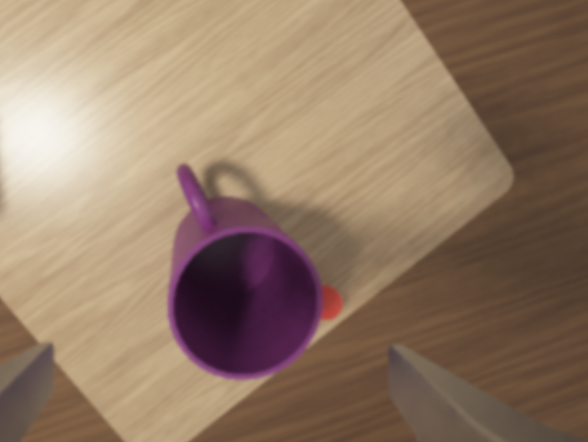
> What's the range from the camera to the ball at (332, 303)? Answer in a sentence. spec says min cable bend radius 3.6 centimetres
It's roughly 32.8 centimetres from the lens.
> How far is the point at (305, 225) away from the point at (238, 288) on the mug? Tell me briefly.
7.2 centimetres
